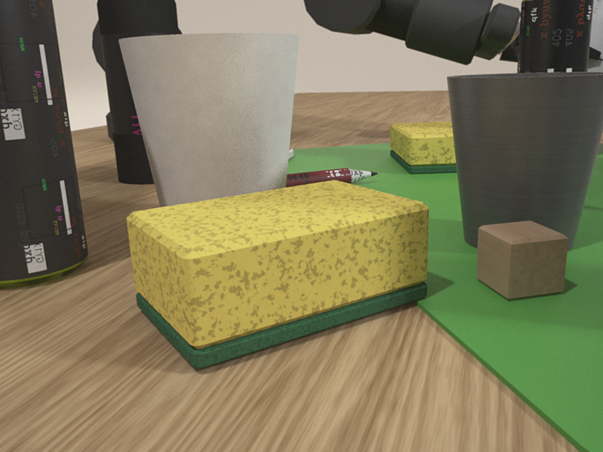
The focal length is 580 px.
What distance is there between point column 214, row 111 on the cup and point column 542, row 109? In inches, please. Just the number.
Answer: 5.7
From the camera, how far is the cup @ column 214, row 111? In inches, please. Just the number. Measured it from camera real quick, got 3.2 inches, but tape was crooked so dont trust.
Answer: 10.7
